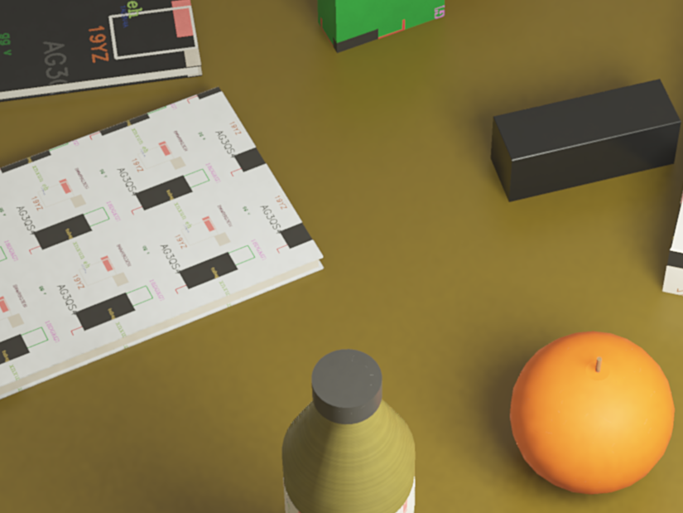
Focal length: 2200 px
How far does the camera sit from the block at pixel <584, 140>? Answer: Looks like 120.9 centimeters.
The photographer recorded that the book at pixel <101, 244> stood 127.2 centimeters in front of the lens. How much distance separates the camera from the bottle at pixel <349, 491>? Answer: It's 101 centimeters away.
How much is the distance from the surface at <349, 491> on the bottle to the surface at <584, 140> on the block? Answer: It comes to 34.9 centimeters.
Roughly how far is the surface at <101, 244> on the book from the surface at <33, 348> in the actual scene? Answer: I get 8 centimeters.
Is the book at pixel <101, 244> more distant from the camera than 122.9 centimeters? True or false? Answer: true
